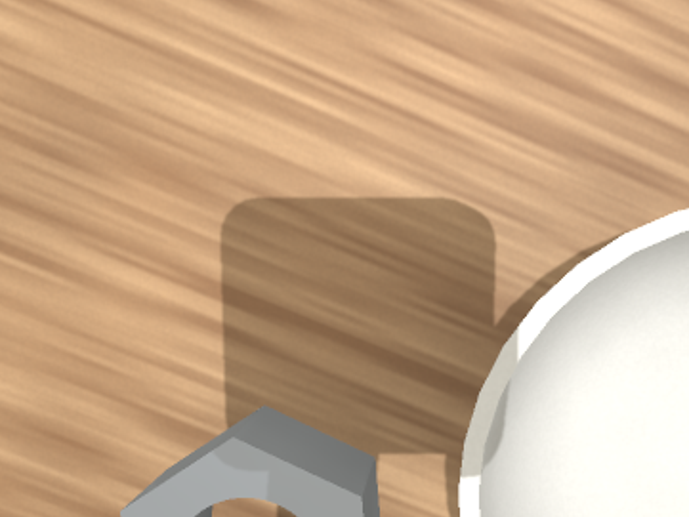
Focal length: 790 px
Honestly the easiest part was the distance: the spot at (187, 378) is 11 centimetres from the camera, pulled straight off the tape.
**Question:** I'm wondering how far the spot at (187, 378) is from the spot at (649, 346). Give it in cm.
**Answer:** Around 6.2 centimetres.

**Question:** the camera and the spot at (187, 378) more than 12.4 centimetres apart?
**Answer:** No.

